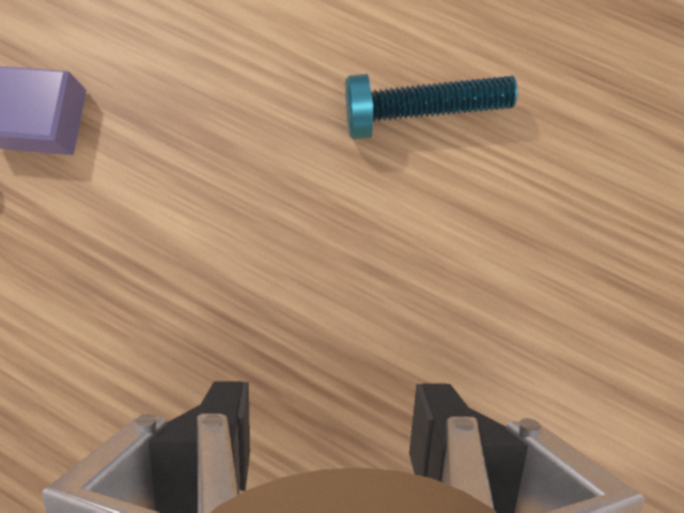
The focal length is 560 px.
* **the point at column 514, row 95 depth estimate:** 20 cm
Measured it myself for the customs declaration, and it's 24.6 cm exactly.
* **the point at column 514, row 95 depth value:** 24.6 cm
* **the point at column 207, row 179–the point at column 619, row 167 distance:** 18.7 cm
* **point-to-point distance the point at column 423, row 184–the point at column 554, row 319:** 8.1 cm
